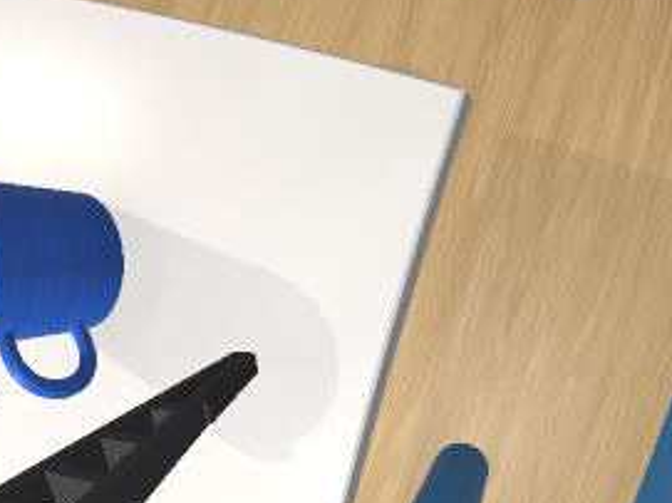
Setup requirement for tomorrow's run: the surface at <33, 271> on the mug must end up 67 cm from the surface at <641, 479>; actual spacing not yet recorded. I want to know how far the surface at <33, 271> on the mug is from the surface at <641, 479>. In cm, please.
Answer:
~90.7 cm
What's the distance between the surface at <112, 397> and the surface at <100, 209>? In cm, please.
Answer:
~10.8 cm
